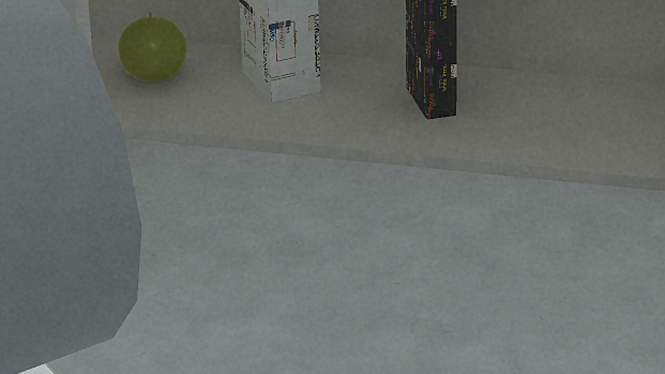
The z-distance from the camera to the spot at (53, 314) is 49 centimeters.
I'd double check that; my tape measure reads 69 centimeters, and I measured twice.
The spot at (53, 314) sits 69 centimeters from the camera.
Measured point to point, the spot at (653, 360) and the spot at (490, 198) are 49 centimeters apart.
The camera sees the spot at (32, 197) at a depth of 67 centimeters.
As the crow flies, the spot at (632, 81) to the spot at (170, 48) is 76 centimeters.
